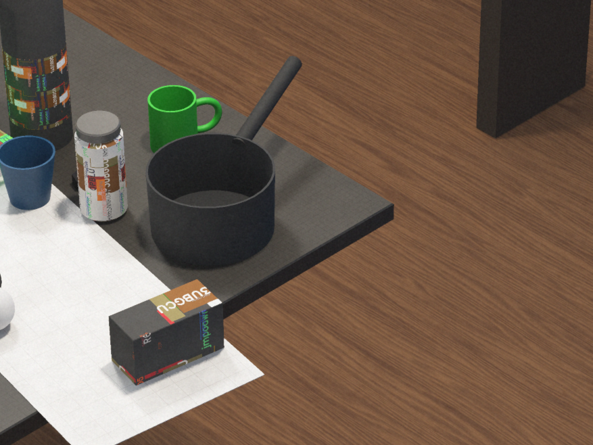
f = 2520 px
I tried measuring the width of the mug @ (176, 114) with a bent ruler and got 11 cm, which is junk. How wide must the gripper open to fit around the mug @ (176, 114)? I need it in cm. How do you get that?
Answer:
Depth ≈ 346.3 cm
Opposite edges: (148, 123), (211, 98)
Apparent size = sqrt((211 - 148)^2 + (123 - 98)^2) = 68 px
Real size = depth * apparent size / focal length = 346.3 * 68 / 2520 = 9.3 cm
